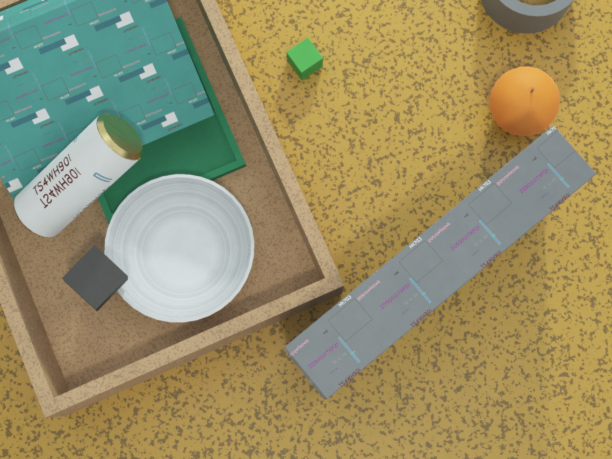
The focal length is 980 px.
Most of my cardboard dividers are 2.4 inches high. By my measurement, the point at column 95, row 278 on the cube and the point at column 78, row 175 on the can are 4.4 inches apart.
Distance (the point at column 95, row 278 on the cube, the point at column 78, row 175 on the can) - 4.4 inches.
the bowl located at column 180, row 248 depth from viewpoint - 45.5 inches.
